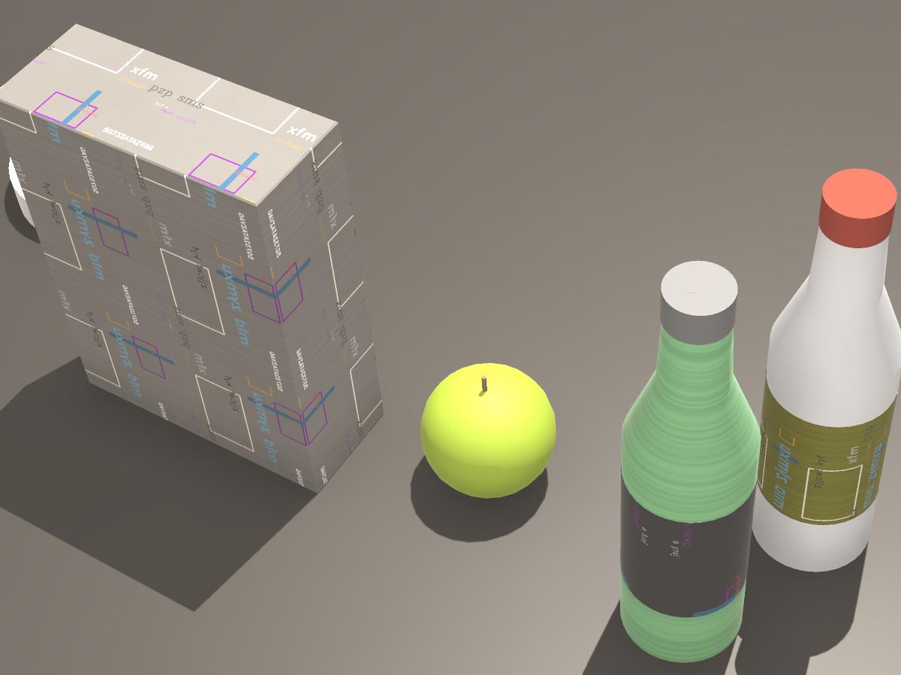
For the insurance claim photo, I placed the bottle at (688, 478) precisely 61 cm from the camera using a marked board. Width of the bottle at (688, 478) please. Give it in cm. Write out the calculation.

Depth = 61.0 cm (from the question)
Opposite edges: (621, 460), (757, 463)
Apparent size = √((757 − 621)² + (463 − 460)²) = 136 px
Focal length ≈ 1700 px
Actual size = depth × apparent size ÷ focal length = 61.0 × 136 ÷ 1700 = 4.9 cm
